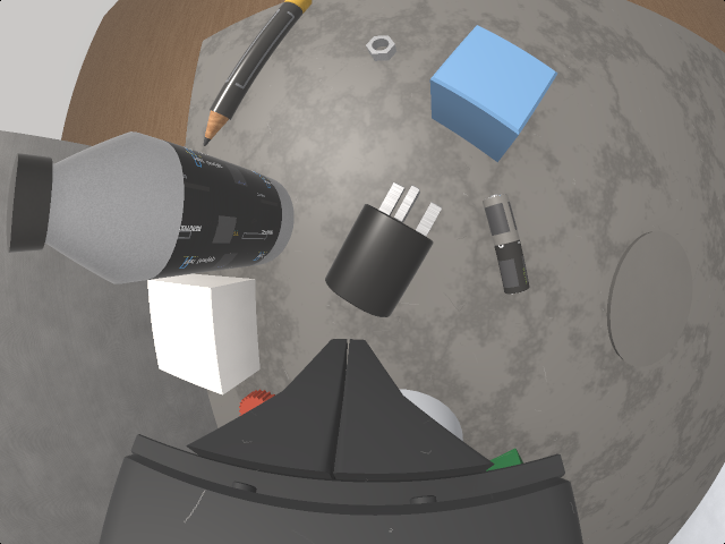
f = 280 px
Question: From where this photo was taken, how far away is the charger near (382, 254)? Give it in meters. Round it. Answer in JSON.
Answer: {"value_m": 0.12}

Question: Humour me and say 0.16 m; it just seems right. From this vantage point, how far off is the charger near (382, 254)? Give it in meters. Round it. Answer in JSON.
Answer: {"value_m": 0.12}

